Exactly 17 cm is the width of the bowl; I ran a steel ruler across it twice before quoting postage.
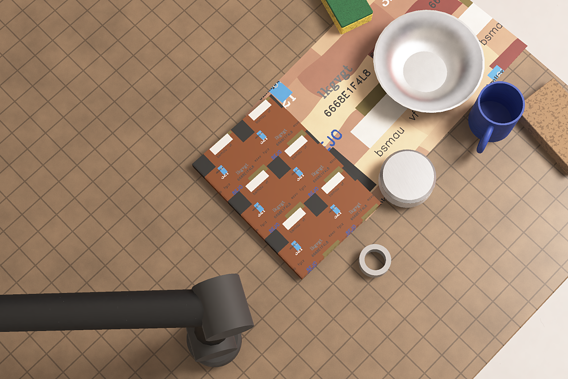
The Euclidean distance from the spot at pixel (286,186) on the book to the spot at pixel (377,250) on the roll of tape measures 17 cm.
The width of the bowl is 17 cm.
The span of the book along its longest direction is 24 cm.
